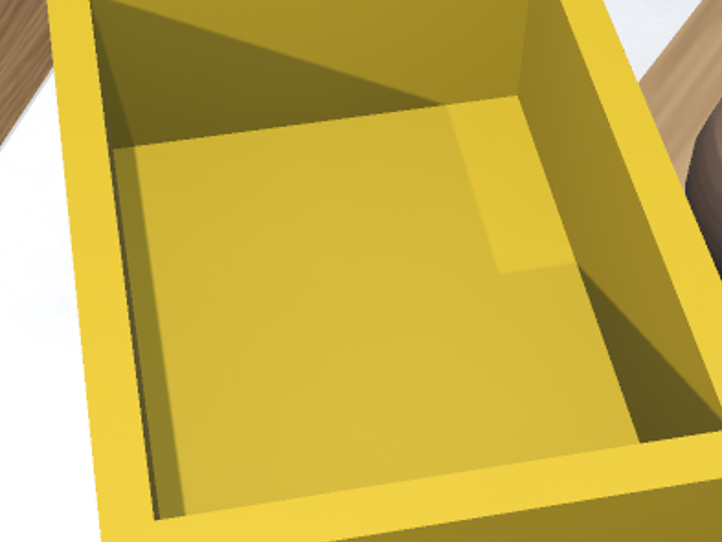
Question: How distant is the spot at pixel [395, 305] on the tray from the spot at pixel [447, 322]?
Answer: 0.4 inches.

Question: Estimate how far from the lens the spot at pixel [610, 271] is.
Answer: 11.8 inches.

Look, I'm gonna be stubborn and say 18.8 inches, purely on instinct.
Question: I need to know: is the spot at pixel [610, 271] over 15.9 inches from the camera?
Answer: No.

